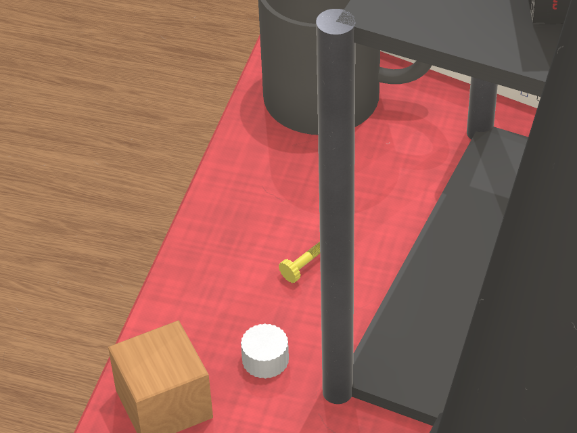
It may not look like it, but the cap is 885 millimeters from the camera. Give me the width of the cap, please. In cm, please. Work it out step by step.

Depth ≈ 88.5 cm (given)
Edge pixels: (241, 352), (288, 349)
Size in pixels = sqrt((288 - 241)^2 + (352 - 349)^2) = 47 px
Focal length ≈ 1580 px
Real size = depth * size in pixels / focal length = 88.5 * 47 / 1580 = 2.6 cm
